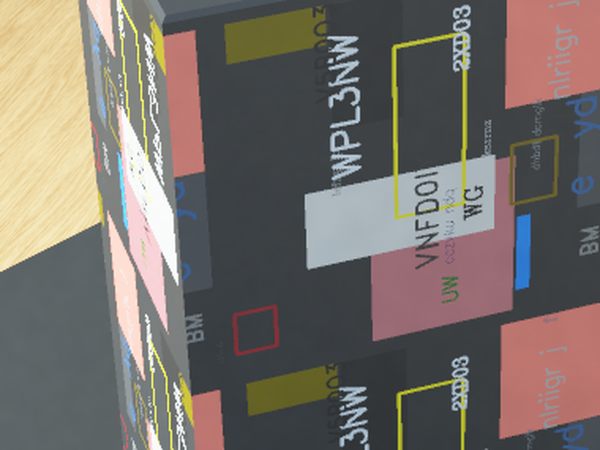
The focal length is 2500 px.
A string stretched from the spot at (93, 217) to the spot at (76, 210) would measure 2.4 cm.
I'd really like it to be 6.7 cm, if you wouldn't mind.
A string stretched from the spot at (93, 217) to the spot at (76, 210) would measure 2.4 cm.
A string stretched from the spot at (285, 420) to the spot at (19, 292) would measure 17.9 cm.
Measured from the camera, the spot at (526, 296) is 38.9 cm away.
